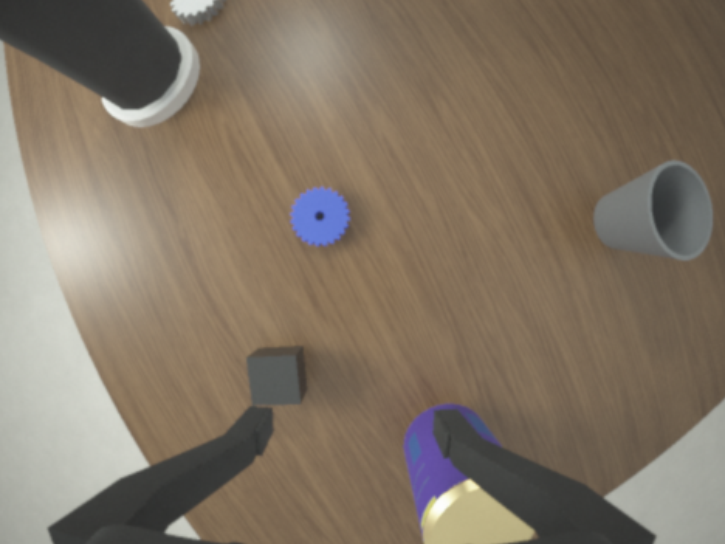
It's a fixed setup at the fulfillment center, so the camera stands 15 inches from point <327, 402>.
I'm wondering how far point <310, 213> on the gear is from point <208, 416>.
The segment joining point <310, 213> on the gear and point <208, 416> has a length of 9.1 inches.
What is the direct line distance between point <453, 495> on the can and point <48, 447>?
In the real scene, point <453, 495> on the can and point <48, 447> are separated by 76.8 inches, point to point.
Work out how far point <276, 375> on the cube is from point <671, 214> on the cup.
Taking depth into account, point <276, 375> on the cube and point <671, 214> on the cup are 15.9 inches apart.
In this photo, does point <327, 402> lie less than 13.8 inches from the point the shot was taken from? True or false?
False.
